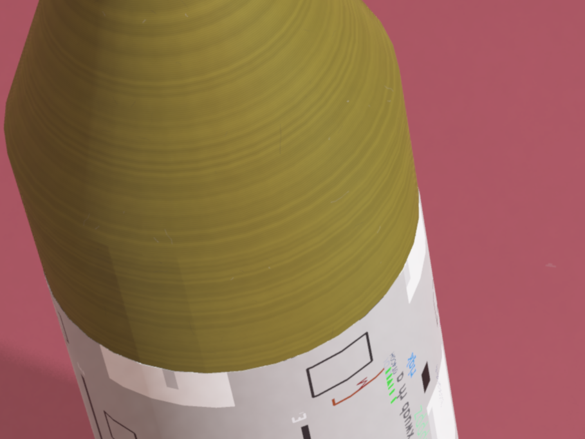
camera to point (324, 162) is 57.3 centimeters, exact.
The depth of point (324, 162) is 57.3 centimeters.
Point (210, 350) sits 59.5 centimeters from the camera.
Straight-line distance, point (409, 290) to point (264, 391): 3.6 centimeters.
